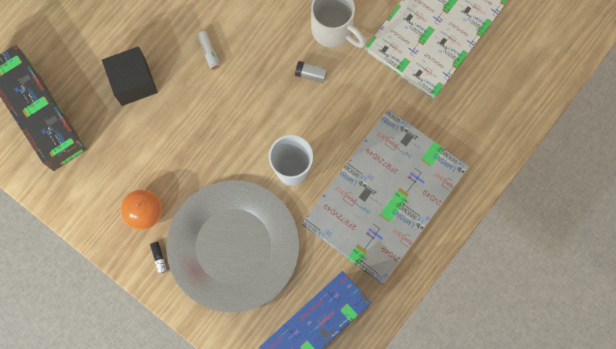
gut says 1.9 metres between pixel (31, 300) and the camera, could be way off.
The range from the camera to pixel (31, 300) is 2.3 metres.
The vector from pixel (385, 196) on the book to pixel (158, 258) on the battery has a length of 0.4 metres.
